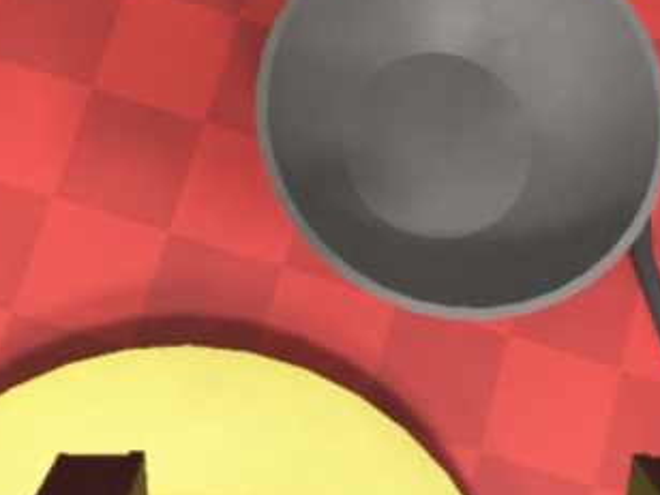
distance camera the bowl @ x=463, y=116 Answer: about 24.4 cm
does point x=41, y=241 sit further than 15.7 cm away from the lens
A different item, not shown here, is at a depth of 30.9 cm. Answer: yes
